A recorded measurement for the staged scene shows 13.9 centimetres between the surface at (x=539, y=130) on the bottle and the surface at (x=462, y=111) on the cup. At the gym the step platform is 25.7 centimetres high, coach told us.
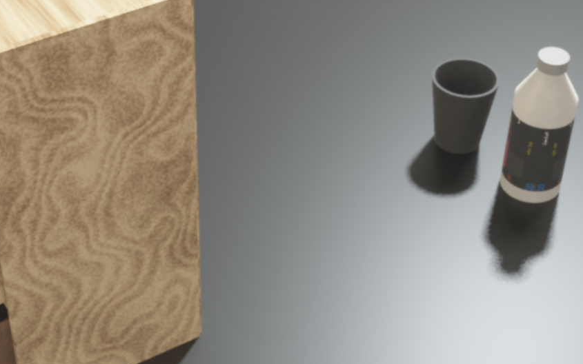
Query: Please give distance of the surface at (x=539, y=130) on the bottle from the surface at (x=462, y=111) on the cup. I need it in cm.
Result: 13.9 centimetres
